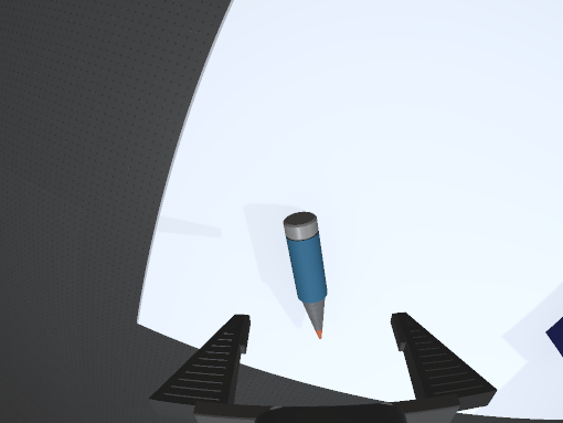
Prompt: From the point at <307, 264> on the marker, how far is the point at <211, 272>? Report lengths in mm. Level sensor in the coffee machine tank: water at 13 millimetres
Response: 68

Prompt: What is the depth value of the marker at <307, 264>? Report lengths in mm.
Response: 190

